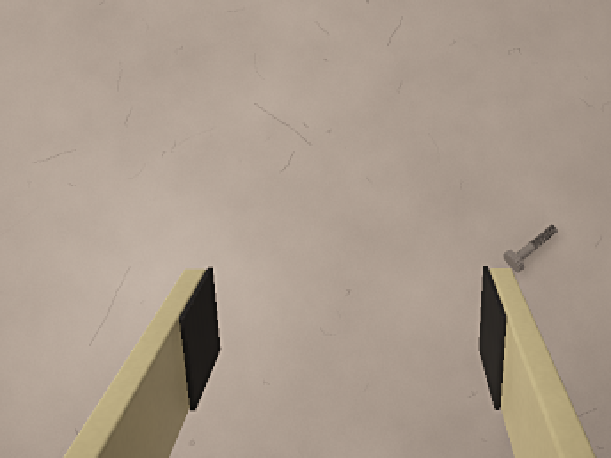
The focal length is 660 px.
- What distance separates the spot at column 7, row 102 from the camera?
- 0.357m
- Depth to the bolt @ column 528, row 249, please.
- 0.324m
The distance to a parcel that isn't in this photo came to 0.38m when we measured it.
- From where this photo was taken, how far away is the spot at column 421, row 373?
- 0.323m
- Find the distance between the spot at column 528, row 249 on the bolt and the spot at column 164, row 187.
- 0.189m
